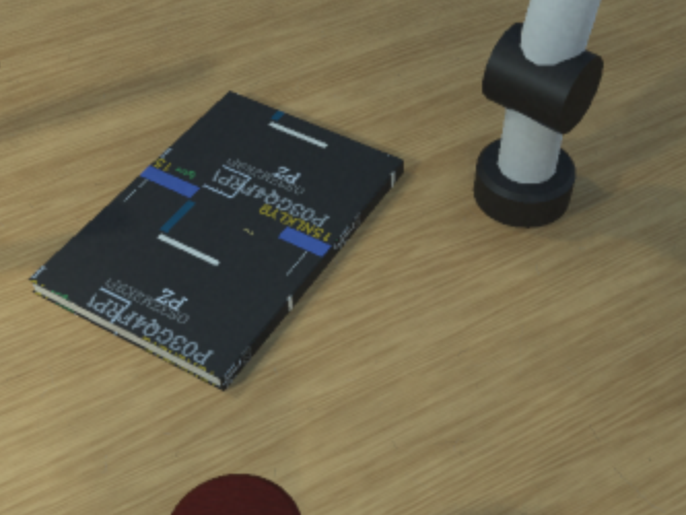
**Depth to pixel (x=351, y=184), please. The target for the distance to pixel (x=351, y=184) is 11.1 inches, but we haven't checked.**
30.4 inches, roughly.

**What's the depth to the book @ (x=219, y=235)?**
Close to 29 inches.

